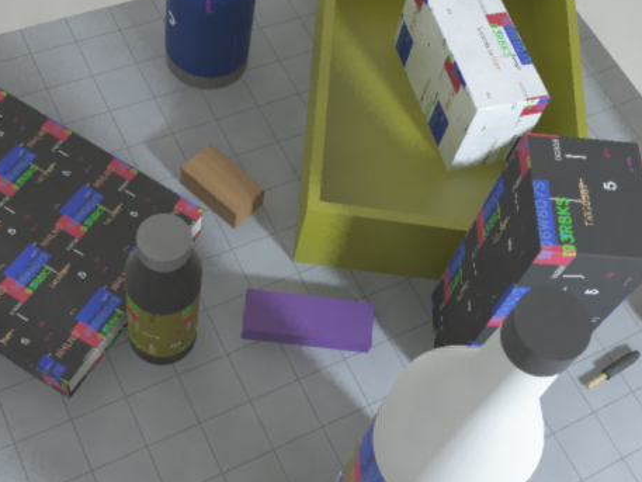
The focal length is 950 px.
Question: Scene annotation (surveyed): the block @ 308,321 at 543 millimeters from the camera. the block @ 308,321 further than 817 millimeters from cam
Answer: no

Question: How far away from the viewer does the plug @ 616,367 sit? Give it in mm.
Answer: about 565 millimeters

